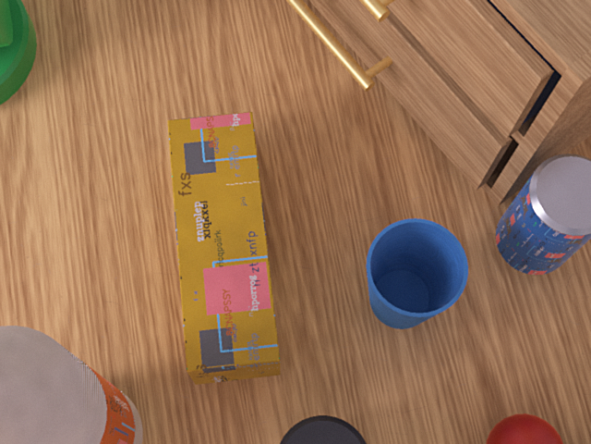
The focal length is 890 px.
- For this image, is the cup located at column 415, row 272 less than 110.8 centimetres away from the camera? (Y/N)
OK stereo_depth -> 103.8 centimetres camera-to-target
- Y
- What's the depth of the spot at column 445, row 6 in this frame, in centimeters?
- Depth: 85.6 centimetres.
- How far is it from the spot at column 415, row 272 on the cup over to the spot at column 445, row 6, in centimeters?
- Straight line: 32.4 centimetres.
